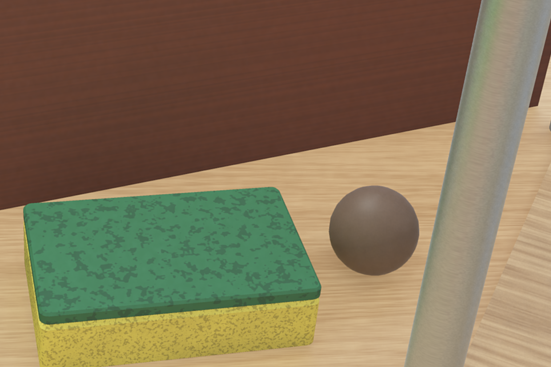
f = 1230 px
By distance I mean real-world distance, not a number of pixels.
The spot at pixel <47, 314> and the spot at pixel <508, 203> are 25.1 cm apart.
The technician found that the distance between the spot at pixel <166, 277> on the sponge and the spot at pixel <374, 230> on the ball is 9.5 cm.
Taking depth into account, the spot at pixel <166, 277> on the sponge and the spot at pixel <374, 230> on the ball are 9.5 cm apart.
